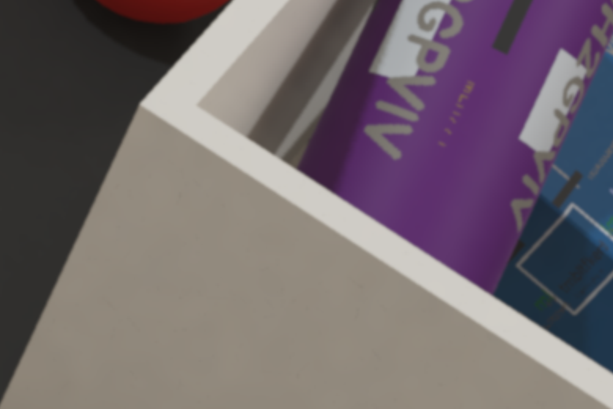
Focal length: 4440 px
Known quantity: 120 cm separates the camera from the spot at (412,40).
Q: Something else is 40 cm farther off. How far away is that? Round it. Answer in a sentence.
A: That comes to 160 cm.
